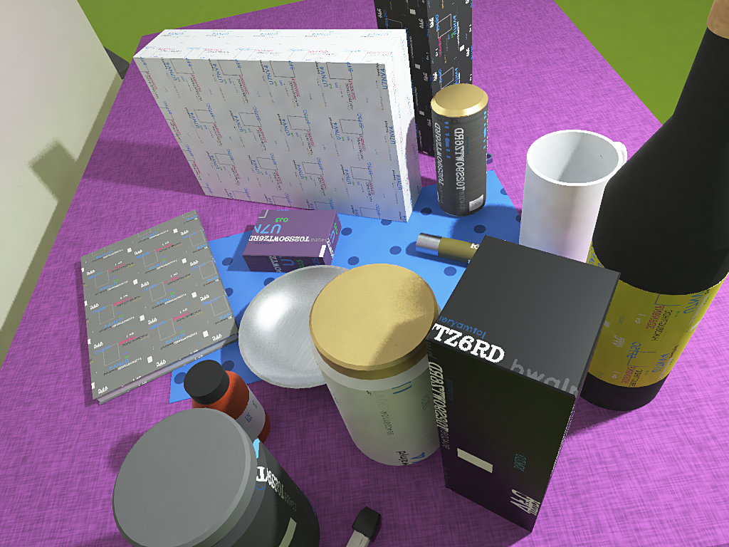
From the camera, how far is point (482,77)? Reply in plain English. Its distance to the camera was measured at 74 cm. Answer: Point (482,77) is at a depth of 74 cm.
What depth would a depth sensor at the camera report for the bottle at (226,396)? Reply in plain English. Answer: Relative to the camera, the bottle at (226,396) sits at a depth of 37.6 cm.
